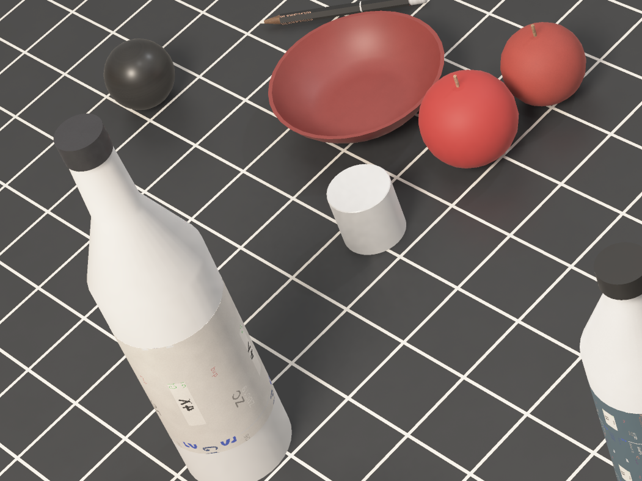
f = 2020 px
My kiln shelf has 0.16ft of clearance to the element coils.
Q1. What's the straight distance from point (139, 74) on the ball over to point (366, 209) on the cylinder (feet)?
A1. Taking depth into account, point (139, 74) on the ball and point (366, 209) on the cylinder are 0.9ft apart.

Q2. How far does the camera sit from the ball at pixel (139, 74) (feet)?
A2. Measured from the camera, the ball at pixel (139, 74) is 5.2ft away.

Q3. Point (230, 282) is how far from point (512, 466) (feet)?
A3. The Euclidean distance from point (512, 466) to point (230, 282) measures 0.9ft.

